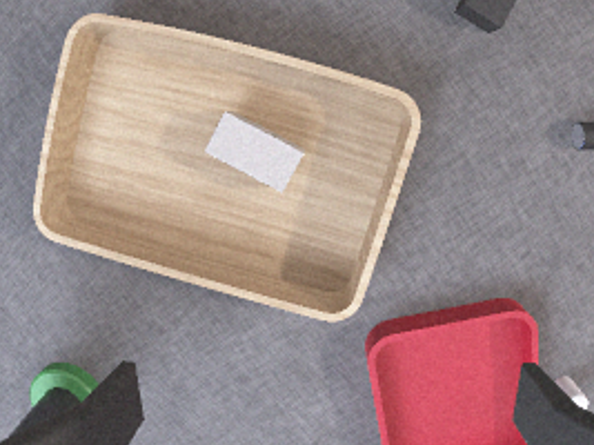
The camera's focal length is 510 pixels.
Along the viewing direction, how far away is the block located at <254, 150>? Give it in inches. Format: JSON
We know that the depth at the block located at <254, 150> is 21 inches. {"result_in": 21}
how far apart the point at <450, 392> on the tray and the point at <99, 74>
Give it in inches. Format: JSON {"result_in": 23.9}
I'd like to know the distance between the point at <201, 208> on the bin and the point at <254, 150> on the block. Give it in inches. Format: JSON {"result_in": 4.5}
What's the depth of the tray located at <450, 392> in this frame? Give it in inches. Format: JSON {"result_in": 25.2}
